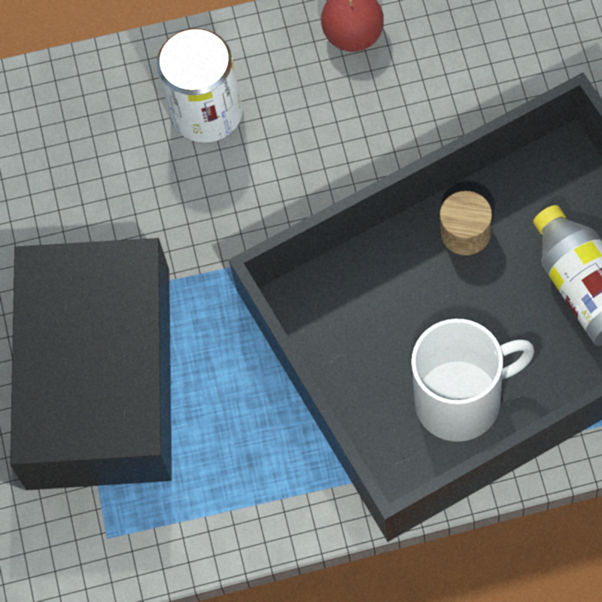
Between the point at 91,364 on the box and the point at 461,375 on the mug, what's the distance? 1.2 feet
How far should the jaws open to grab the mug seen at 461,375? 0.3 feet
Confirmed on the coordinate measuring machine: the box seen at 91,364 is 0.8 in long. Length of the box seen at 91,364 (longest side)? It looks closer to 0.8 feet, so I'd double-check that 0.8 in.
